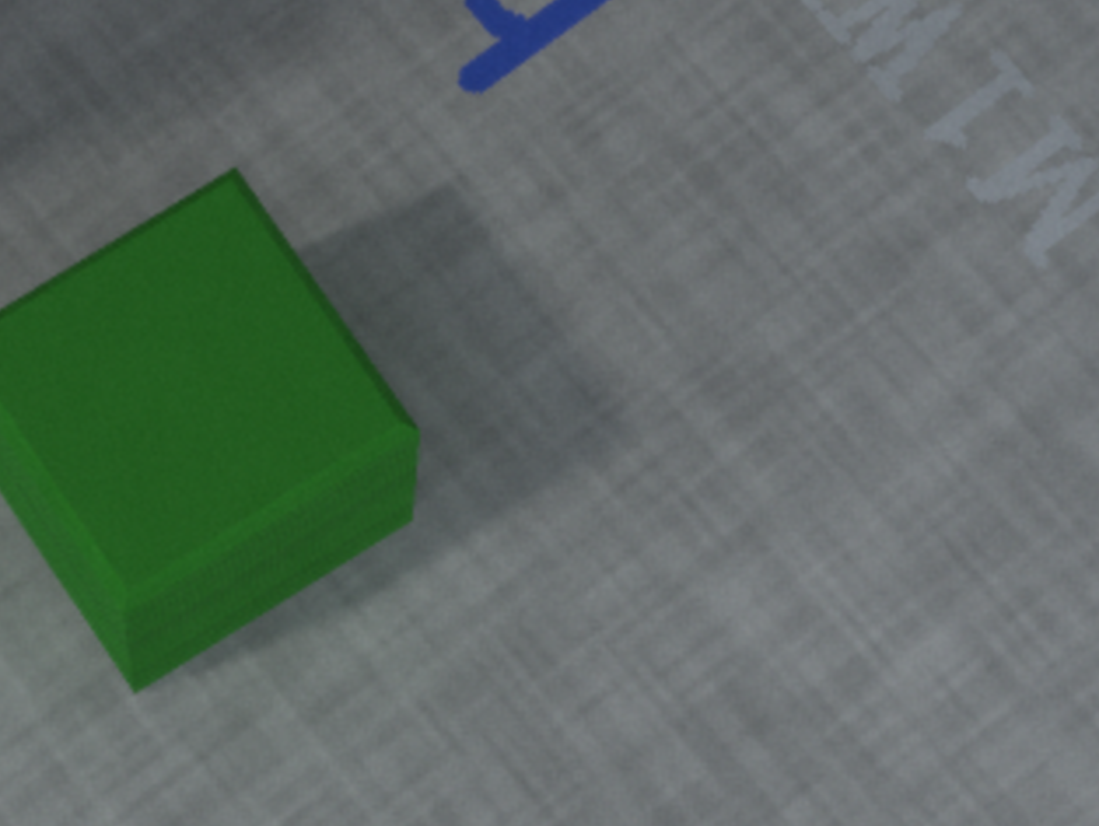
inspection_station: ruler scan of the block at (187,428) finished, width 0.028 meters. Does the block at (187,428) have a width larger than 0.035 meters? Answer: no
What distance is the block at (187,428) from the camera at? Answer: 0.285 meters
